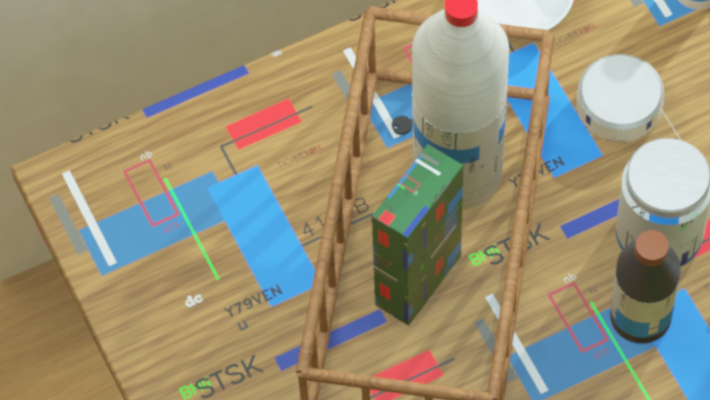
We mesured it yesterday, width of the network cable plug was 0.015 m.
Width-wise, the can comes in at 0.08 m.
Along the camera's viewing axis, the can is 2.73 m out.
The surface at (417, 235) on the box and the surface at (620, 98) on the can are 0.32 m apart.
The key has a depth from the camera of 2.75 m.
